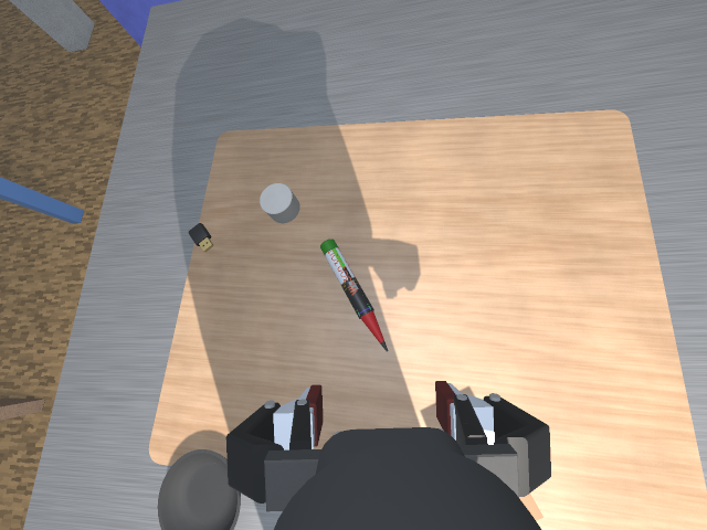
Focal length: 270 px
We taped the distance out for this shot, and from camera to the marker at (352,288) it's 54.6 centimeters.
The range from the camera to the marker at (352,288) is 54.6 centimeters.
